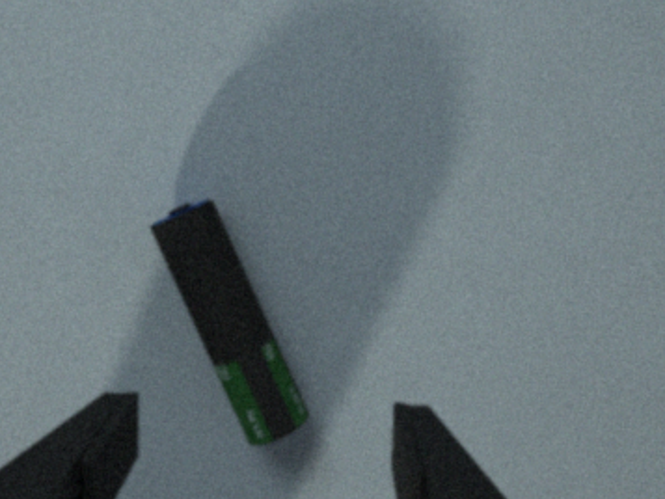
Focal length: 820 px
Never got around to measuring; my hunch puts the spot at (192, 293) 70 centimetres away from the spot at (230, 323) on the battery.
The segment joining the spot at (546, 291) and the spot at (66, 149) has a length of 14 centimetres.
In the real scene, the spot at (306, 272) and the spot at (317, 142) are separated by 3.7 centimetres, point to point.
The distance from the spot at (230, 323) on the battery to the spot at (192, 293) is 1.2 centimetres.
